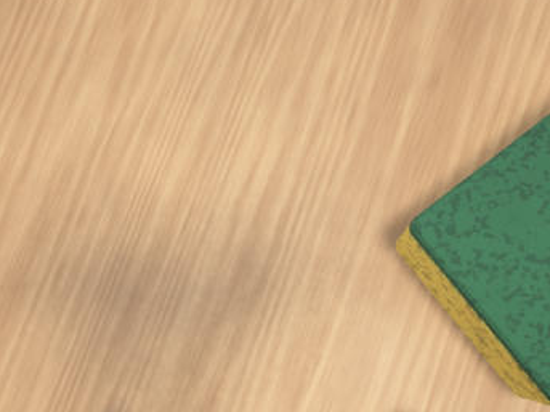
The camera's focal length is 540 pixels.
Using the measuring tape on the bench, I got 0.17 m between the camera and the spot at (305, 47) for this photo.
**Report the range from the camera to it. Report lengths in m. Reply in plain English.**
It's 0.17 m away.

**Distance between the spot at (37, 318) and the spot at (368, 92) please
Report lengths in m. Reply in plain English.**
It comes to 0.12 m.

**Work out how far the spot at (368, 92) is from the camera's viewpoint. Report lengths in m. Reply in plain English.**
That's 0.16 m.

